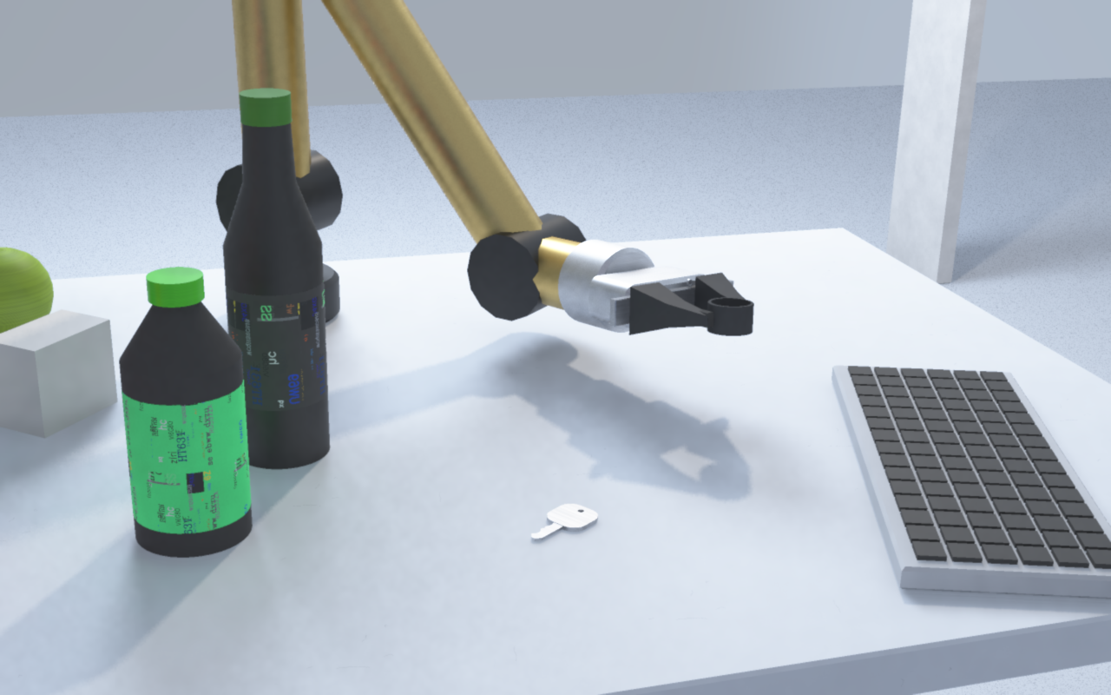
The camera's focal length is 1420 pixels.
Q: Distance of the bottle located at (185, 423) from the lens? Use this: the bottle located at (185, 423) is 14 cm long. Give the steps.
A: True size = 14.0 cm (from the question)
Edges: (173, 267), (194, 556)
Size in the image = sqrt((194 - 173)^2 + (556 - 267)^2) = 290 px
Depth = focal length * true size / size in the image = 1420 * 14.0 / 290 = 68.6 cm
